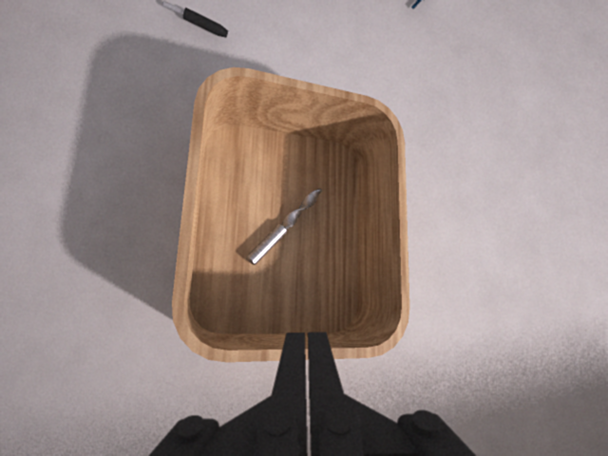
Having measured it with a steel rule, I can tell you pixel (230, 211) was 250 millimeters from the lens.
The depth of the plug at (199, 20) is 265 millimeters.
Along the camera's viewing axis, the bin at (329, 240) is 270 millimeters out.
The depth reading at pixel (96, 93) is 239 millimeters.
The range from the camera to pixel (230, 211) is 250 millimeters.
